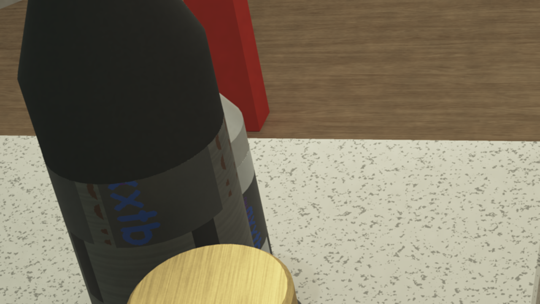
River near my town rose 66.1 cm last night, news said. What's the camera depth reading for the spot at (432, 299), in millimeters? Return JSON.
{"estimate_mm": 580}
